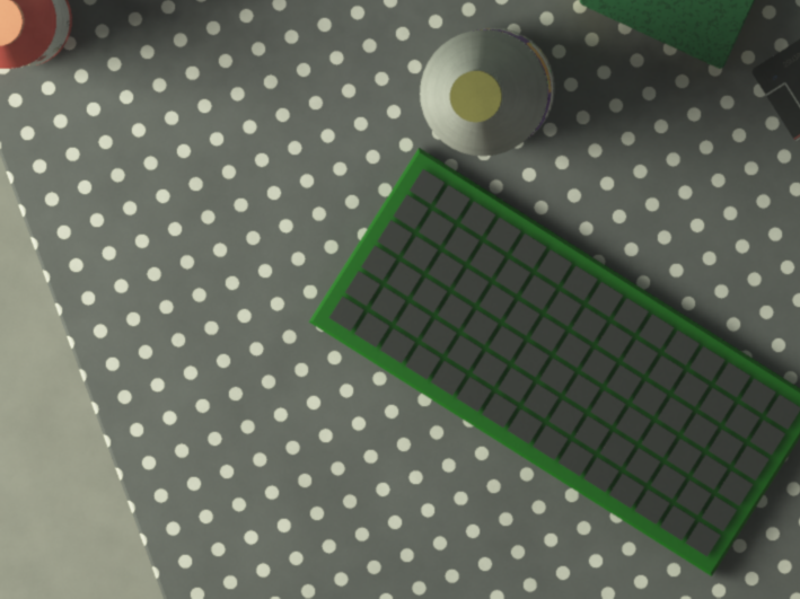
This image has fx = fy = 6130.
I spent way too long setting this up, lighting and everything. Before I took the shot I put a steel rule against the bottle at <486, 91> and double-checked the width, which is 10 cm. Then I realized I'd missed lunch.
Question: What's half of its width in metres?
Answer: 0.05 m.

